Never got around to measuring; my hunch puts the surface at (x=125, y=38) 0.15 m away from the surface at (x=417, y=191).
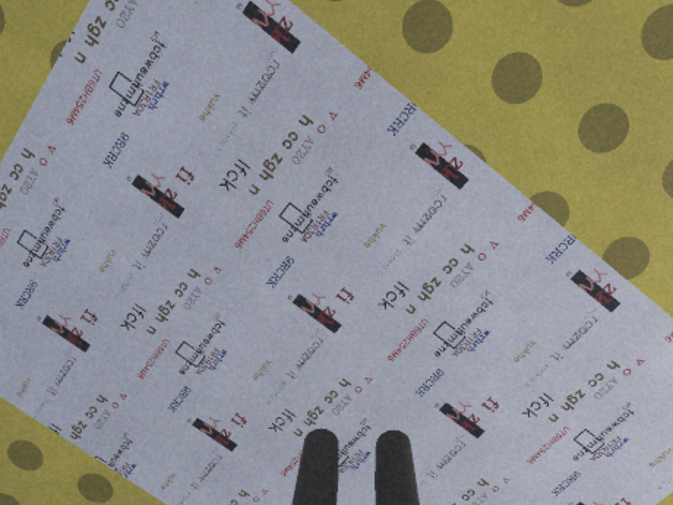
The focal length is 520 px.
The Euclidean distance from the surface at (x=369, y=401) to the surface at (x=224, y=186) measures 0.106 m.
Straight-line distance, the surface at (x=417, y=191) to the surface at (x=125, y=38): 0.116 m.
